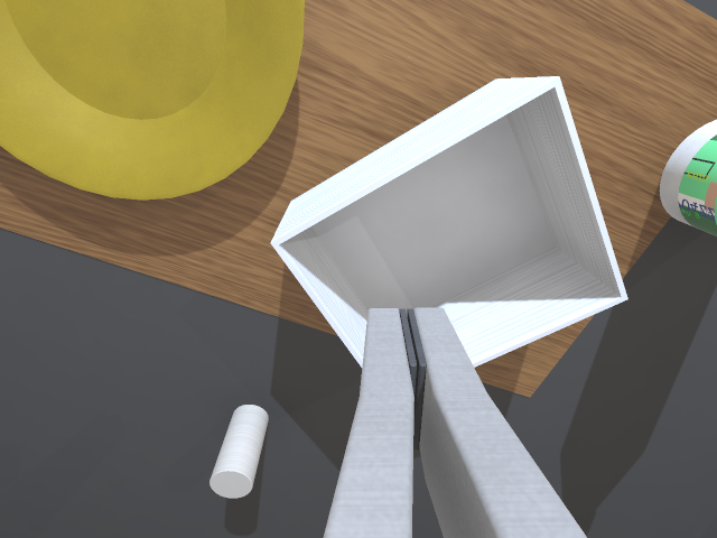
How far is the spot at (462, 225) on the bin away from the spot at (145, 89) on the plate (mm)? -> 195 mm
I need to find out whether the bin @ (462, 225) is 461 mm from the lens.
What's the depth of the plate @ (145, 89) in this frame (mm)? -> 204 mm
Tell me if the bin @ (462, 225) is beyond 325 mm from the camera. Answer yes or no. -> No
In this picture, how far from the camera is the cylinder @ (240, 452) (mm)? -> 268 mm
